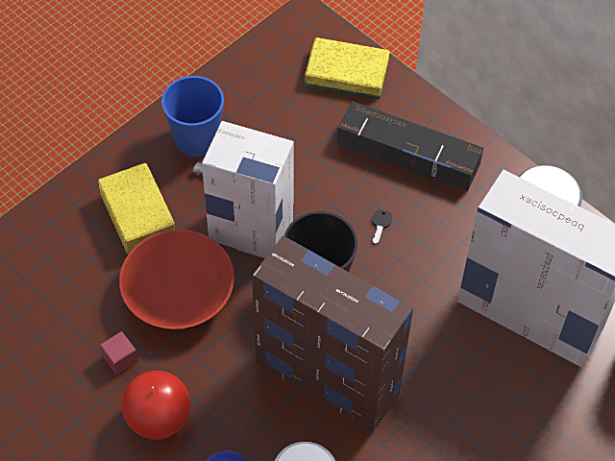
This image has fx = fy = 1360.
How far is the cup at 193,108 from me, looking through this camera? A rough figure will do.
It's 172 centimetres away.
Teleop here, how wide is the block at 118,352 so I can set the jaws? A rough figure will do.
Somewhere near 3 centimetres.
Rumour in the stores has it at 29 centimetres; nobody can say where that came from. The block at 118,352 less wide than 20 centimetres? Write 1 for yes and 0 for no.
1
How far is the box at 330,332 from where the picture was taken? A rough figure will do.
Its depth is about 139 centimetres.
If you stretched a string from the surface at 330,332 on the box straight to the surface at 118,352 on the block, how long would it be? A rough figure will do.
28 centimetres
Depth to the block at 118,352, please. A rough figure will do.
Its depth is about 154 centimetres.
